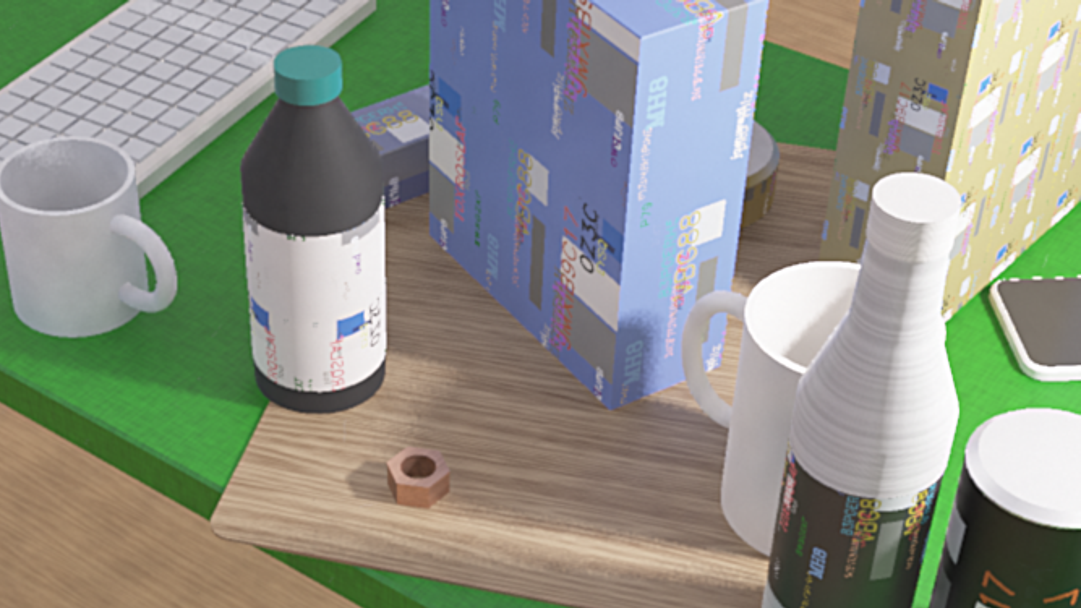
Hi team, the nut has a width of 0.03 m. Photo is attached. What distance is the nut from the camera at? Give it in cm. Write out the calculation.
Real size ≈ 3.0 cm (as stated)
Opposite edges: (388, 473), (447, 481)
Apparent size = √((447 - 388)² + (481 - 473)²) = 60 px
Focal length ≈ 1960 px
Depth = focal length · real size / apparent size = 1960 · 3.0 / 60 = 98.0 cm
